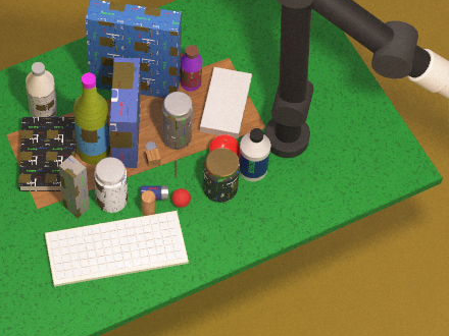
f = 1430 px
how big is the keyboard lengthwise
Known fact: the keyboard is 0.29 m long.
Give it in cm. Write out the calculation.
Real size = 29.0 cm (as stated)
Answer: 29.0 cm
